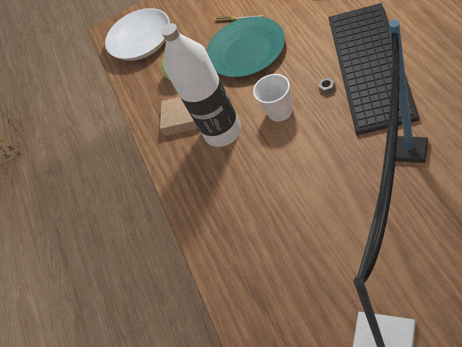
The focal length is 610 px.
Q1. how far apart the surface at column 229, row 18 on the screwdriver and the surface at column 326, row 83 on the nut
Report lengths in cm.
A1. 35.7 centimeters.

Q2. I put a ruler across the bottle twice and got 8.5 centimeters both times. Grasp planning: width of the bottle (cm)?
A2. 8.5 centimeters.

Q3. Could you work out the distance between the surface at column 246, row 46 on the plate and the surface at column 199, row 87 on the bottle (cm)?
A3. 34.3 centimeters.

